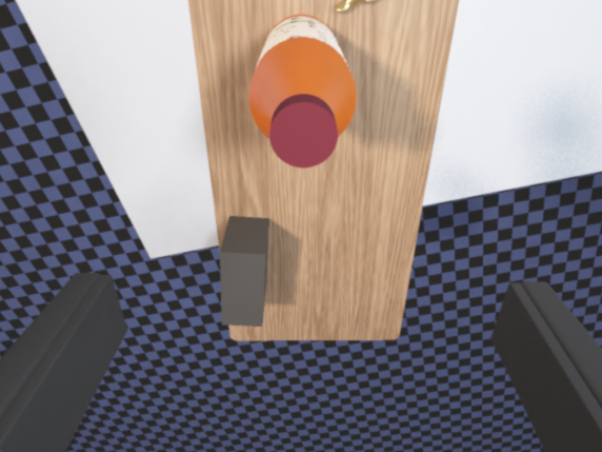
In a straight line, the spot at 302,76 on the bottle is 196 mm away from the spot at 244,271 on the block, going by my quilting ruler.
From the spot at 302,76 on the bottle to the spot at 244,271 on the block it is 196 mm.
